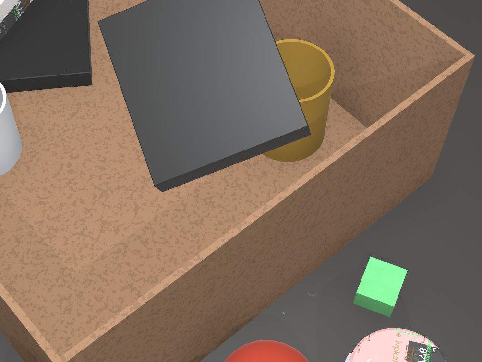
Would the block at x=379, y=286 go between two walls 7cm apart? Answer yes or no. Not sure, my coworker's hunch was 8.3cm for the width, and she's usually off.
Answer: yes
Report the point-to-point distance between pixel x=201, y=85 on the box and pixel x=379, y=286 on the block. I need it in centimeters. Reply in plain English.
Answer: Going straight from pixel x=201, y=85 on the box to pixel x=379, y=286 on the block covers 22.9cm.
